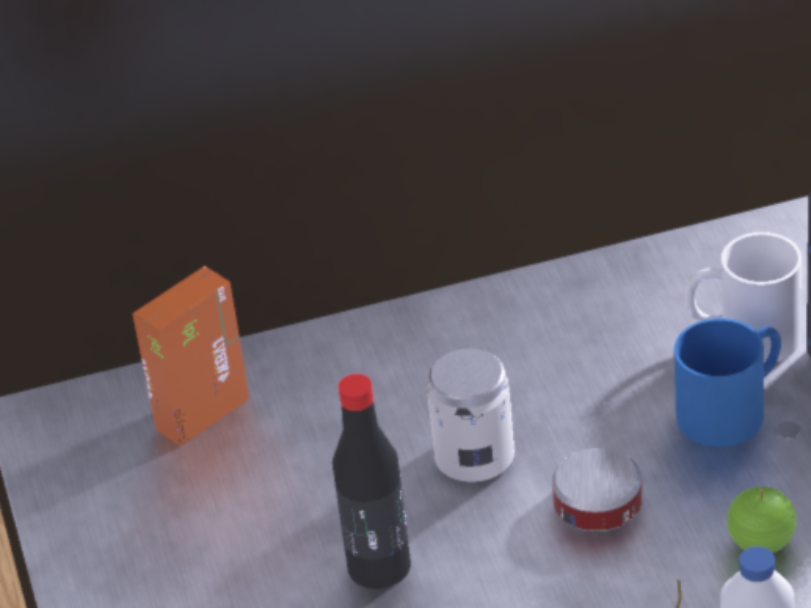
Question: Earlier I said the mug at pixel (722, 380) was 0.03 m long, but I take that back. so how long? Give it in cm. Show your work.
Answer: Distance from the camera ≈ 282.3 cm
Edges: (727, 318), (727, 445)
Span in pixels = 445 - 318 = 127 px
Focal length ≈ 2920 px
Actual span = distance from the camera · span in pixels / focal length = 282.3 · 127 / 2920 = 12.3 cm
